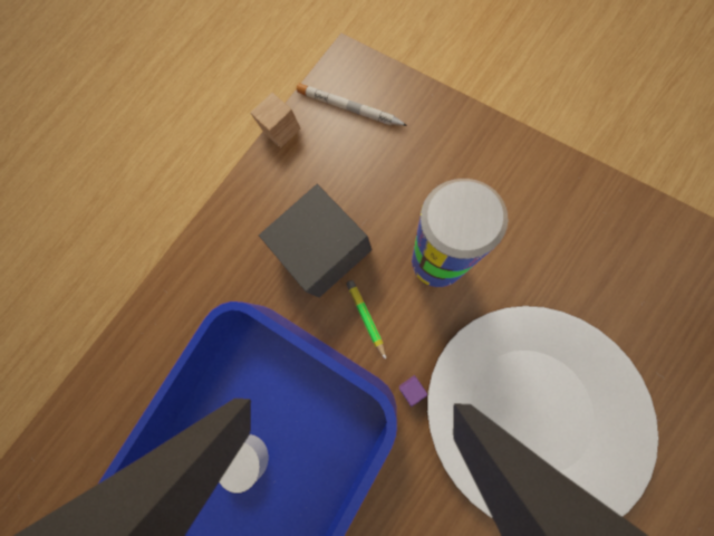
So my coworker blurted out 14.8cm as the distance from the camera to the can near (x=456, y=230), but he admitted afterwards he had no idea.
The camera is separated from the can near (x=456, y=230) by 19cm.
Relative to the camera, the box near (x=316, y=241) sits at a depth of 28.8cm.
